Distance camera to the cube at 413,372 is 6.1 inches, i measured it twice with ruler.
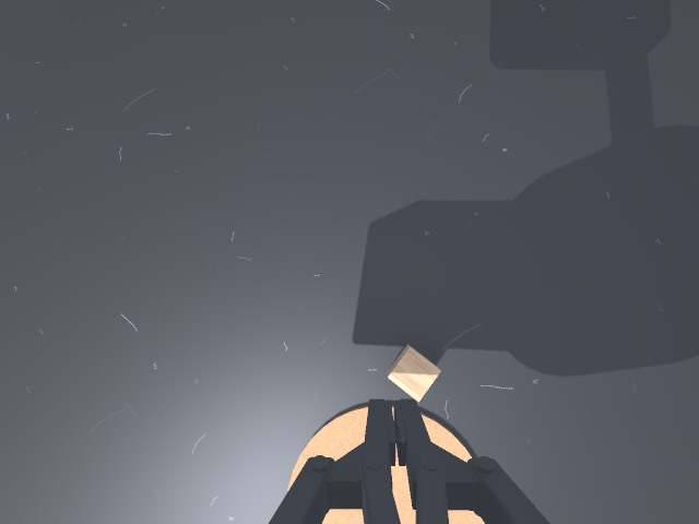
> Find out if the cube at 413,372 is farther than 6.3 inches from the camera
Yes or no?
No
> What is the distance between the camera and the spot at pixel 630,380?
6.3 inches
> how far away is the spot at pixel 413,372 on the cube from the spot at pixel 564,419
2.9 inches
